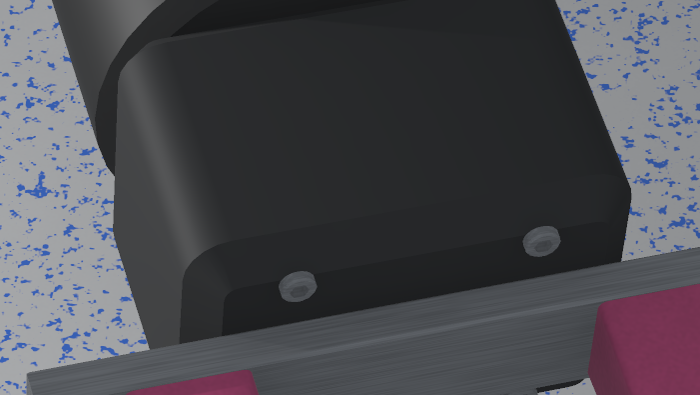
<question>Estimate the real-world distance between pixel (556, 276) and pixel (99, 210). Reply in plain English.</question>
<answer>I get 375 mm.</answer>
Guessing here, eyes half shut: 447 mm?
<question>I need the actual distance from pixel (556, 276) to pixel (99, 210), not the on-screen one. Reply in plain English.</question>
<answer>My estimate is 375 mm.</answer>
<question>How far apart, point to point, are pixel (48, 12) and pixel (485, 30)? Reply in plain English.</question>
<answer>That's roughly 414 mm.</answer>
